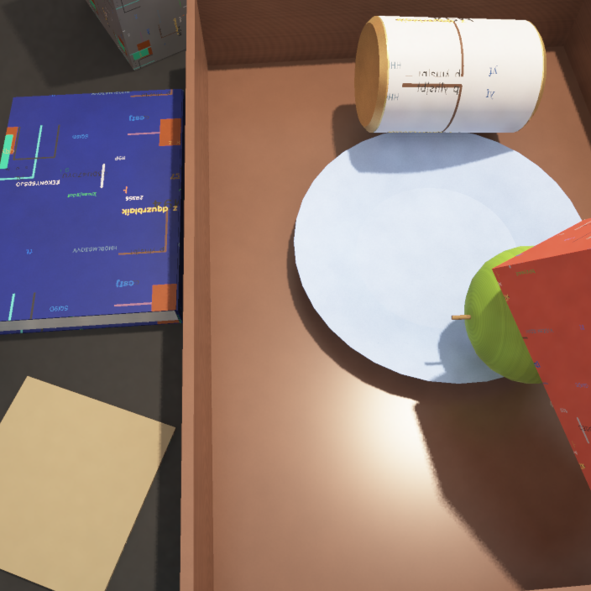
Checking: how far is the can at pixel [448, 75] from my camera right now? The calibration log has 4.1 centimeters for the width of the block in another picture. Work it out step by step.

Physical size ≈ 7.0 cm
Endpoints: (450, 18), (450, 132)
Size in the image = 132 - 18 = 114 px
Focal length ≈ 640 px
Distance from the camera = focal length · physical size / size in the image = 640 · 7.0 / 114 = 39.3 cm
